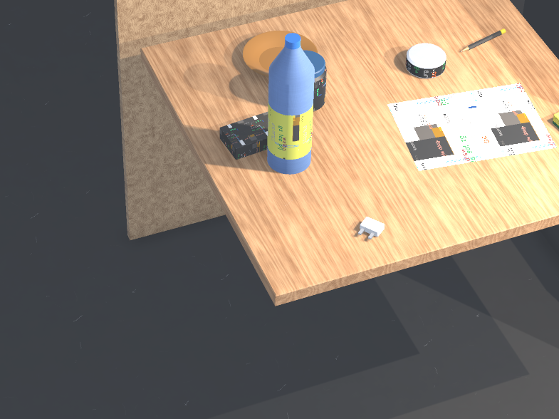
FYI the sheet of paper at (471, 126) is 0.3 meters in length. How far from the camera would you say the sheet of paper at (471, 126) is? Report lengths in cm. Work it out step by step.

True span = 30.0 cm (as stated)
Edges: (403, 137), (538, 115)
Apparent span = sqrt((538 - 403)**2 + (137 - 115)**2) = 137 px
Focal length ~ 1700 px
Distance = focal length * true span / apparent span = 1700 * 30.0 / 137 = 372.3 cm
